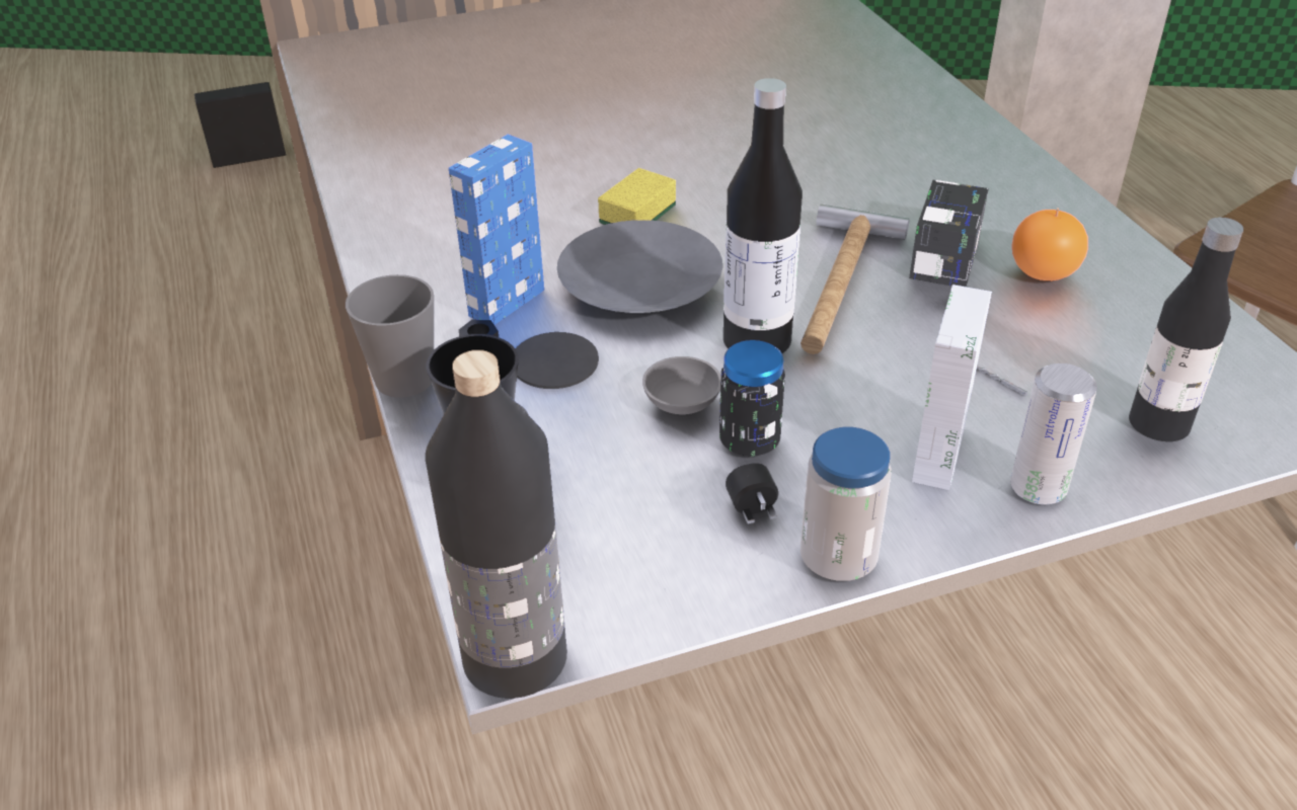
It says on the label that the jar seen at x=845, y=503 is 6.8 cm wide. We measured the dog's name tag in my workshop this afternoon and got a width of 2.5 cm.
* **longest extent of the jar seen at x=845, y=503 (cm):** 13.9
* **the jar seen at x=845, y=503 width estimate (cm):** 6.8
